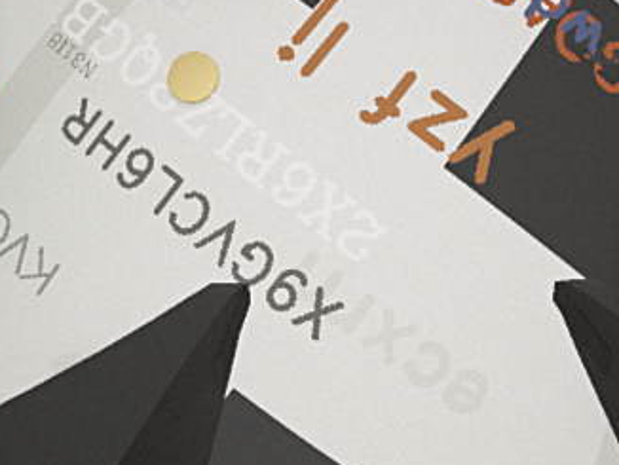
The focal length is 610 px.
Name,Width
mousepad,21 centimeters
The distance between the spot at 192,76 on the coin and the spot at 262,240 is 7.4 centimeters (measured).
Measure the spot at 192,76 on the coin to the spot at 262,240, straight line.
7.4 centimeters

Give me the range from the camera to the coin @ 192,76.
24.6 centimeters

